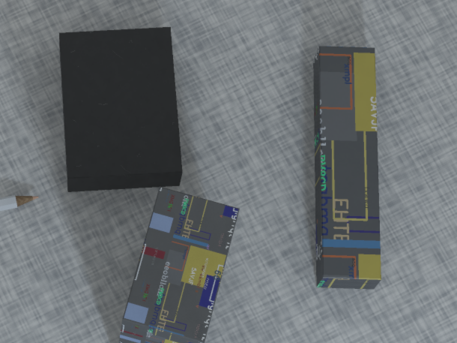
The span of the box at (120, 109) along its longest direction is 0.4 ft.
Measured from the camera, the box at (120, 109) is 4.5 ft away.
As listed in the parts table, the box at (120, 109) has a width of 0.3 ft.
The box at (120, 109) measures 0.3 ft across.
